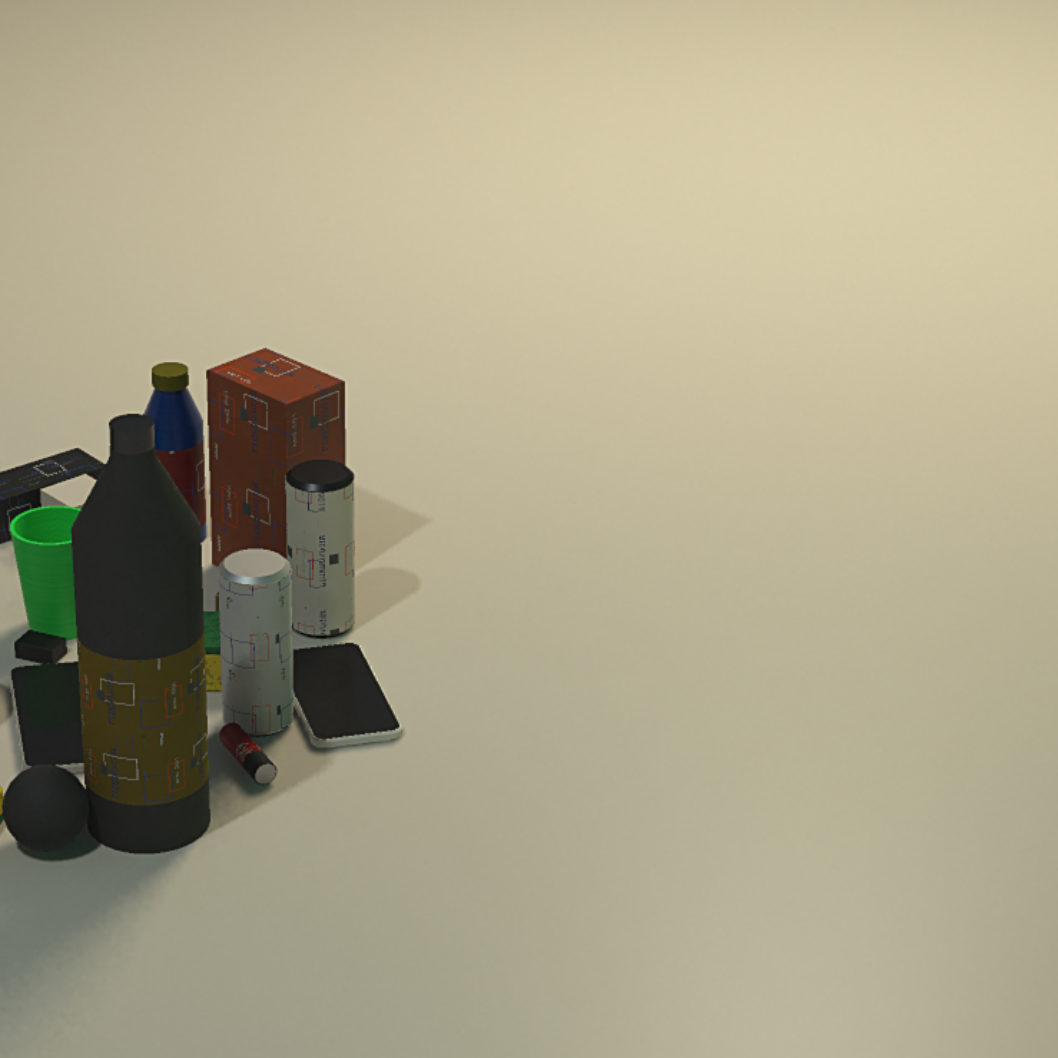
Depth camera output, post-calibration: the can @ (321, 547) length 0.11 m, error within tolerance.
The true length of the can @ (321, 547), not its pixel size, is 0.11 m.
